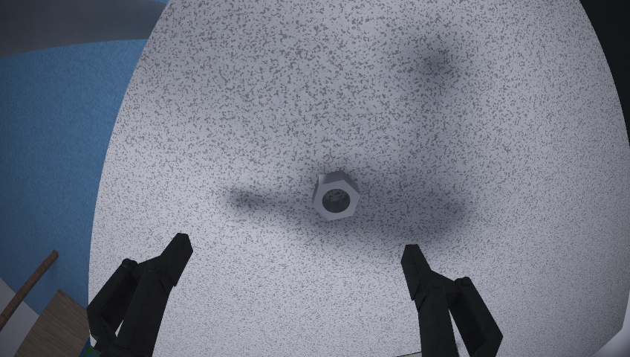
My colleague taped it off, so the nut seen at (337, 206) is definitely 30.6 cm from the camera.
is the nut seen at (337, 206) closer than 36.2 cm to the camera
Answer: yes
